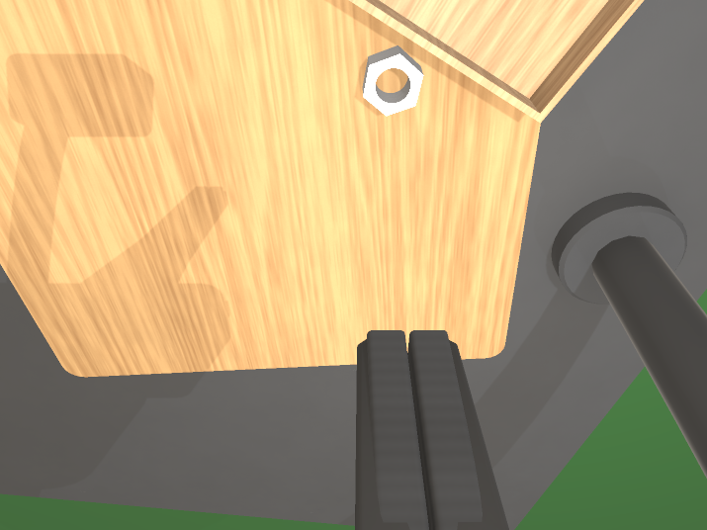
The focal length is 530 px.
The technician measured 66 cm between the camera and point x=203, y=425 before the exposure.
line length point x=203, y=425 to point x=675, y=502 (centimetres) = 278.7
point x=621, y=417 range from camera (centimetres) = 216.2
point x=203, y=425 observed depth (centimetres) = 66
